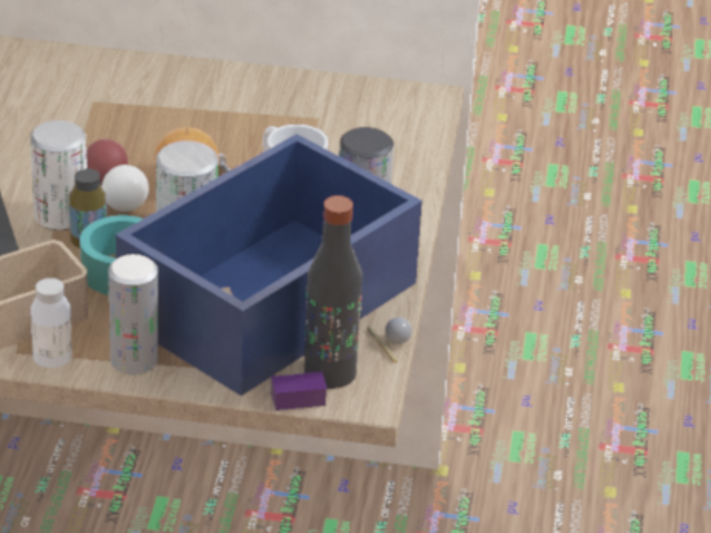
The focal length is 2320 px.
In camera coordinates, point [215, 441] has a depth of 3.6 m.
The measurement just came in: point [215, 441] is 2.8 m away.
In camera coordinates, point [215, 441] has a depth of 2.8 m.
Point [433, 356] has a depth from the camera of 2.7 m.
